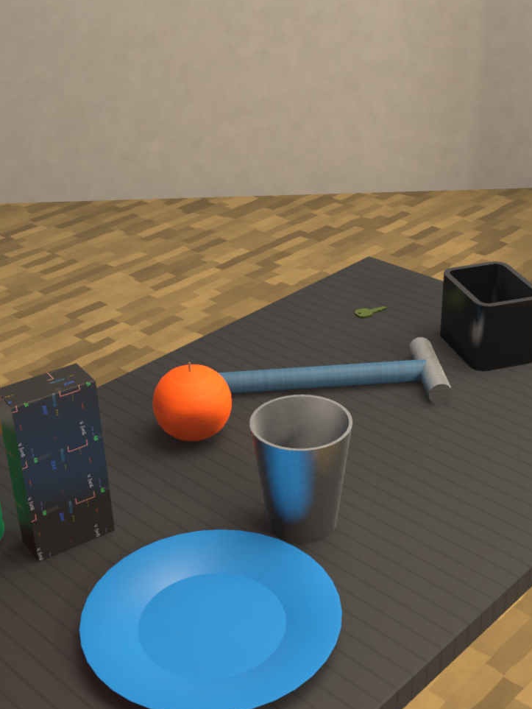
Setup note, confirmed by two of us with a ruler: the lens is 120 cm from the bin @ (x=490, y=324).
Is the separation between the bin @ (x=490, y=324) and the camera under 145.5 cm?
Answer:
yes
